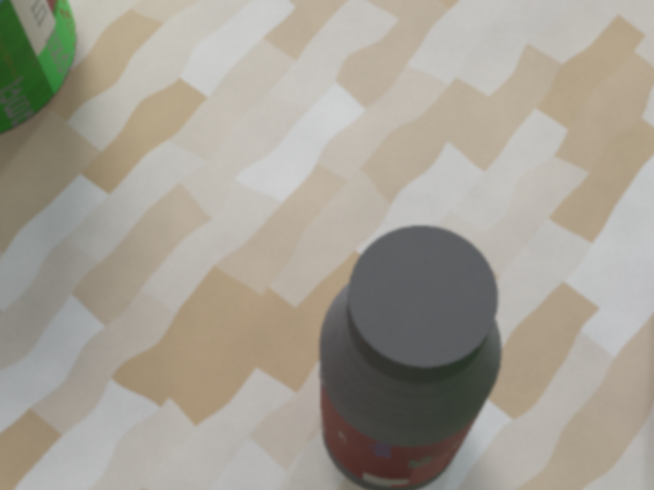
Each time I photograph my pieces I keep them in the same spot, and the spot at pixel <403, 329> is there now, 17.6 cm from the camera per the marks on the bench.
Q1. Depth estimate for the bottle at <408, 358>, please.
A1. 17.4 cm from the camera.

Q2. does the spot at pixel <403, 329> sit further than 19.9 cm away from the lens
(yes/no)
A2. no

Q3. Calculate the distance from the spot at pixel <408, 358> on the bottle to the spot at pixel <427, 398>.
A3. I get 1.8 cm.

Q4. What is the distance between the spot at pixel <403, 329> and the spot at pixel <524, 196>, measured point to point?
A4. Straight line: 12.3 cm.

